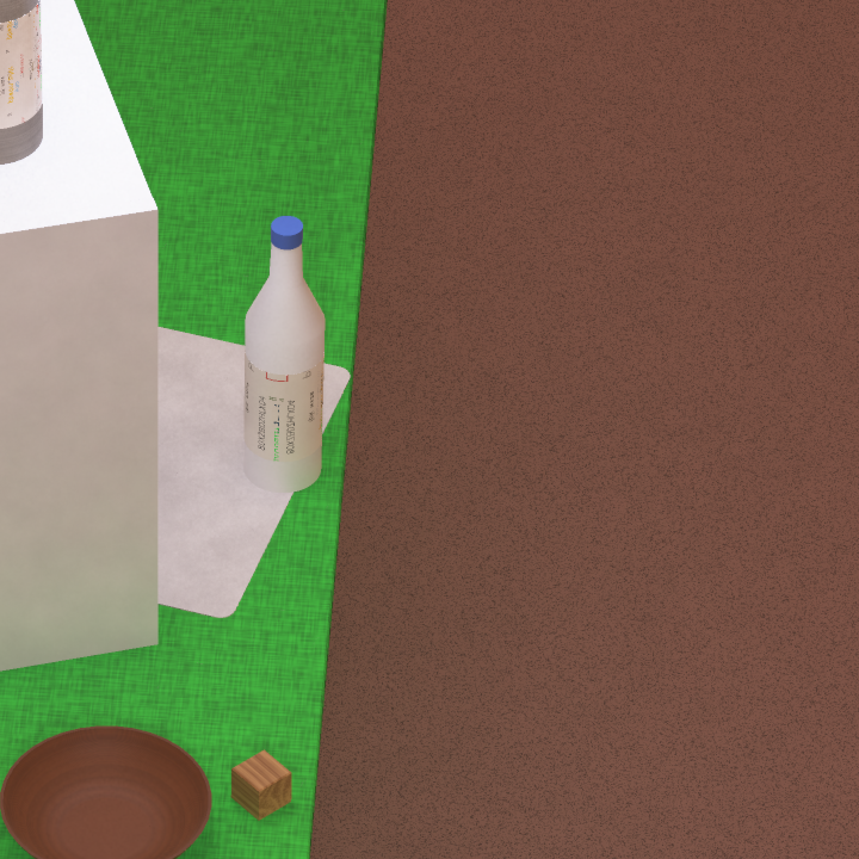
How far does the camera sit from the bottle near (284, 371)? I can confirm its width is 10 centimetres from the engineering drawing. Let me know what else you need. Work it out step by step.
Real size = 10.0 cm (from the question)
Opposite edges: (244, 353), (323, 354)
Apparent size = sqrt((323 - 244)**2 + (354 - 353)**2) = 79 px
Focal length ~ 5310 px
Depth = focal length * real size / apparent size = 5310 * 10.0 / 79 = 672.2 cm
